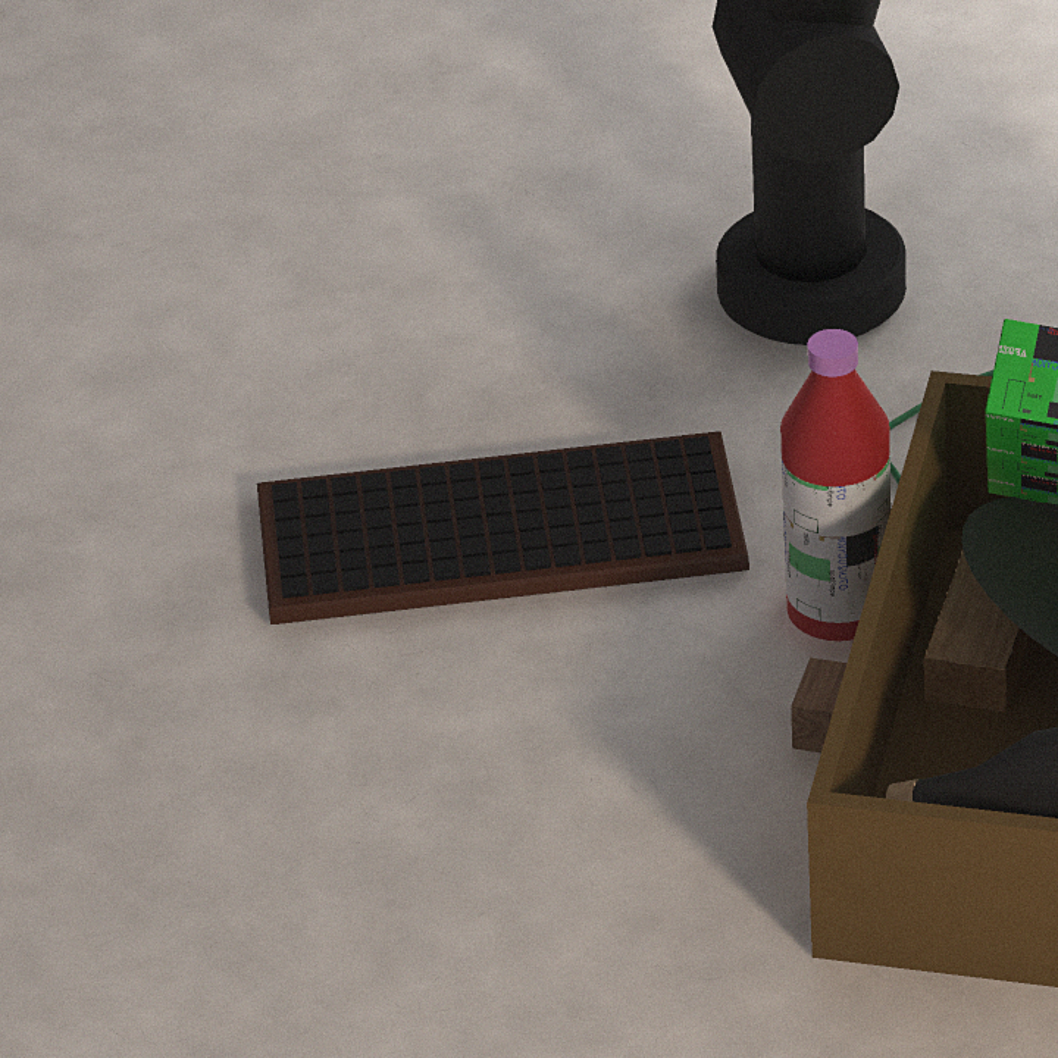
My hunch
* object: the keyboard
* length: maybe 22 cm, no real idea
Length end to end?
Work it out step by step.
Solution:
Depth: about 300.2 cm
Edges: (263, 553), (735, 501)
Size in the image = sqrt((735 - 263)^2 + (553 - 501)^2) = 475 px
Focal length: about 4750 px
True size = depth * size in the image / focal length = 300.2 * 475 / 4750 = 30.0 cm
